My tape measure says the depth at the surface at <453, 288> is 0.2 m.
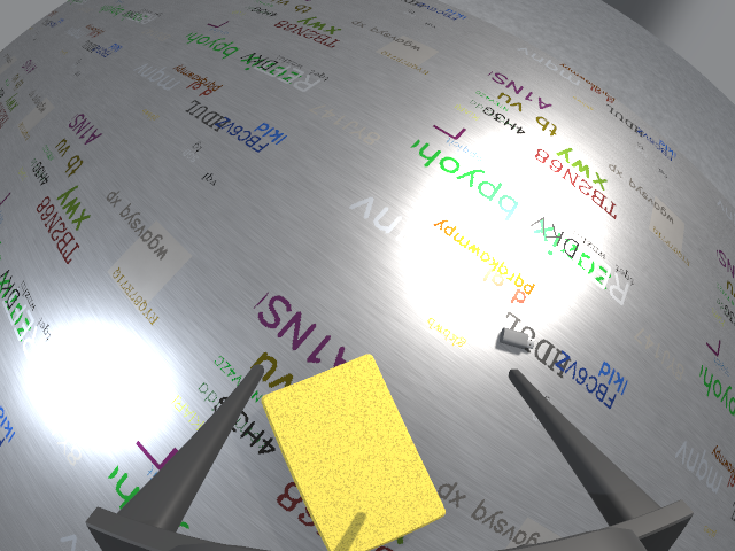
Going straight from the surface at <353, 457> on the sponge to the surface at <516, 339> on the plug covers 0.106 m.
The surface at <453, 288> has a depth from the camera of 0.2 m.
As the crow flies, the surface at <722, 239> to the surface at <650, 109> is 1.663 m.
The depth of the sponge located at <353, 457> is 0.142 m.
